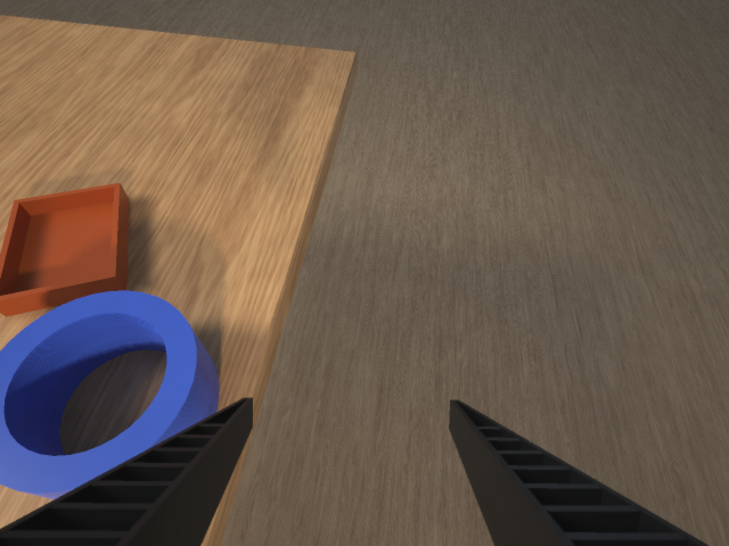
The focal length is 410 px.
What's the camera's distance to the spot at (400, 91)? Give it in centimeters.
I'd say 201 centimetres.
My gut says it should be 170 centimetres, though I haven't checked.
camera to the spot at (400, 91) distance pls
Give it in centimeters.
About 201 centimetres.
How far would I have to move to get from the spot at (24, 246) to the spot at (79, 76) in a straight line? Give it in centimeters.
26 centimetres or so.
